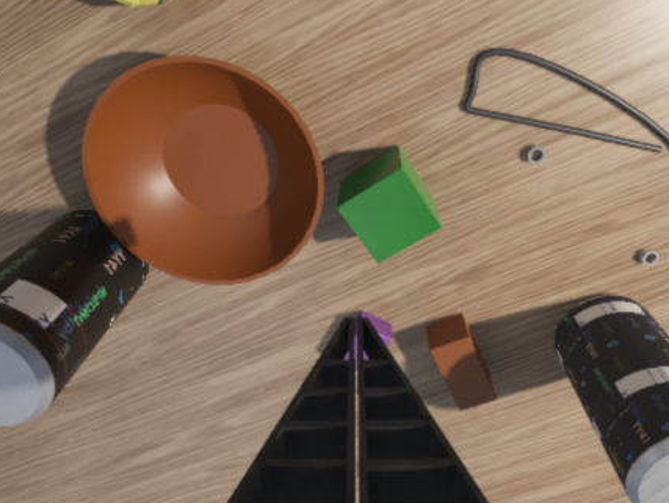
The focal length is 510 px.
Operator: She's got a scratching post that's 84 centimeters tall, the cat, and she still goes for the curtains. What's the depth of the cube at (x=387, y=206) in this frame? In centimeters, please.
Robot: 27
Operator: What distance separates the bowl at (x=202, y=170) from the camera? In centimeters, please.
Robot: 31
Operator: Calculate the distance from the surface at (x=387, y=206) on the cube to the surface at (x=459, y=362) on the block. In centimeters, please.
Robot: 13
